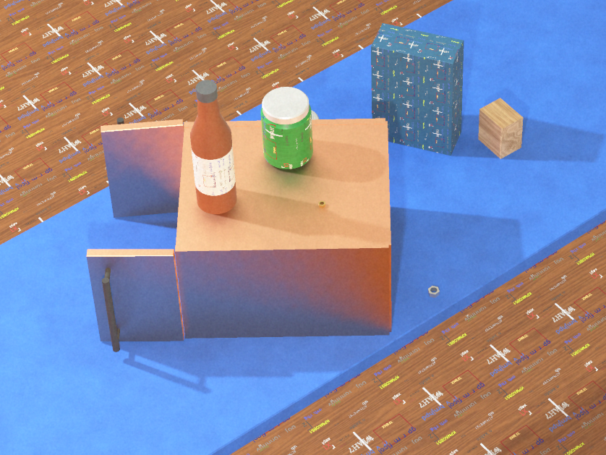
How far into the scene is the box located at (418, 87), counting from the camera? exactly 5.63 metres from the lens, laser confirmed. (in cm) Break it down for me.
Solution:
Distance ≈ 563.0 cm (as stated)
There's nothing to calculate: the depth is 563.0 cm.
